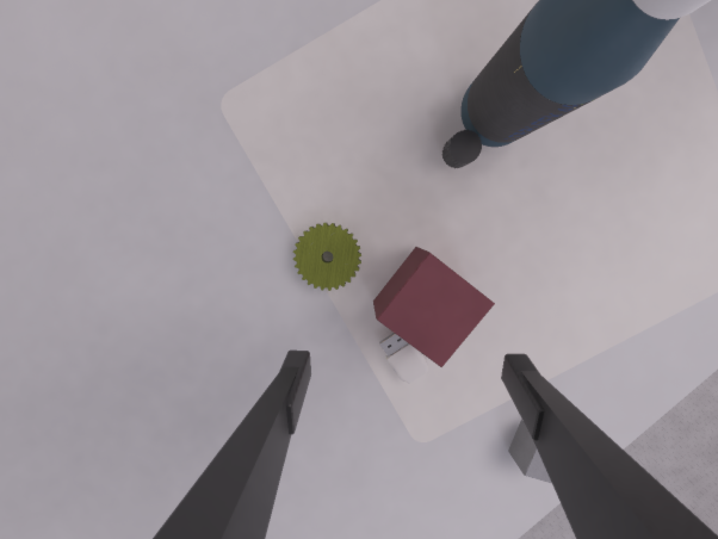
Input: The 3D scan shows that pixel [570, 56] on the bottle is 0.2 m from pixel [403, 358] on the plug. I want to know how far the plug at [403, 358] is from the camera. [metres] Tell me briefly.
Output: 0.26 m from the camera.
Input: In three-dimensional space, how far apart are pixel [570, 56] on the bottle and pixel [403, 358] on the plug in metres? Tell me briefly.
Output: The stated value is 0.2 m.
